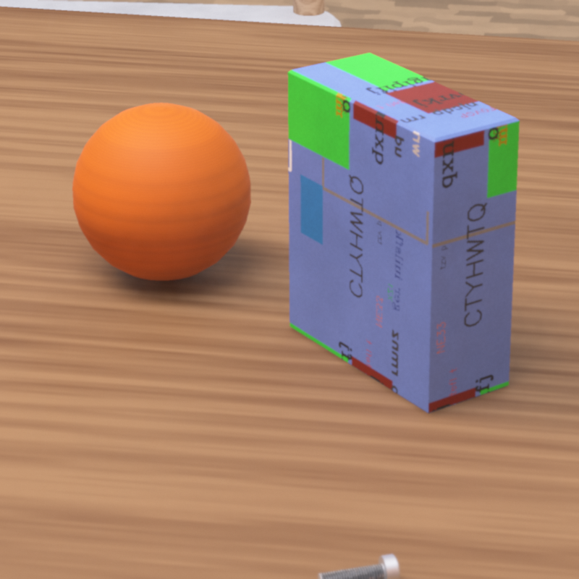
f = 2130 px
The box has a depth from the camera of 59.7 cm.
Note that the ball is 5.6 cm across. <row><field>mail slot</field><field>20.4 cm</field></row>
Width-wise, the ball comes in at 5.6 cm.
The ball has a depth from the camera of 65.8 cm.
